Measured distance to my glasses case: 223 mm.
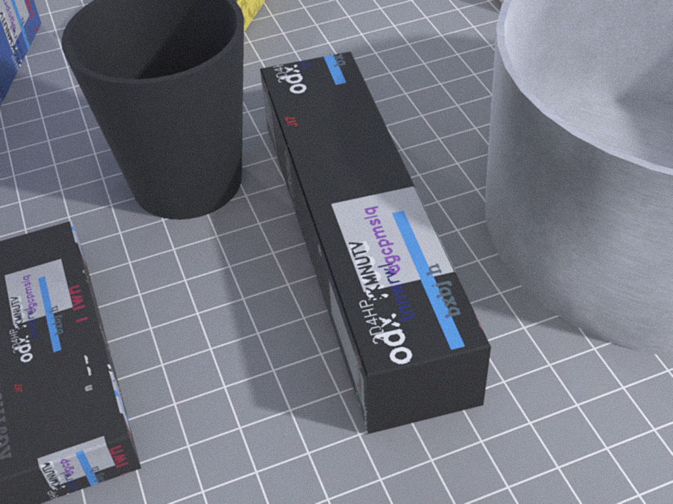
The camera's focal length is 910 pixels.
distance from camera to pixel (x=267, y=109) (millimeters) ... 448
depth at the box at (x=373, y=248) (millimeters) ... 357
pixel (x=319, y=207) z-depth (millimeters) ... 374
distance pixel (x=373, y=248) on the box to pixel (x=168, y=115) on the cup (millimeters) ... 101
